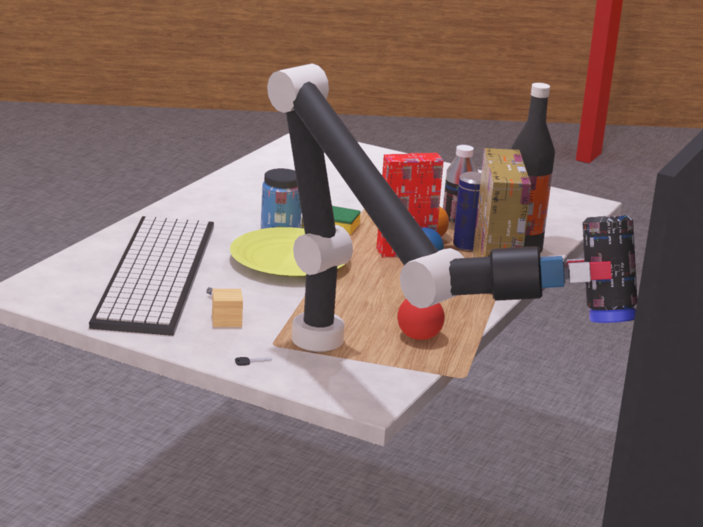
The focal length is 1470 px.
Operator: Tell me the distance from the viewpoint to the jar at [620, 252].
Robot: 1.77 metres.
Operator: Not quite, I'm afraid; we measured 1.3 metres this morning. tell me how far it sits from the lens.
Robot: 1.3 metres.
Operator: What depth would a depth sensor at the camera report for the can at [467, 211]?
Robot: 1.88 metres.
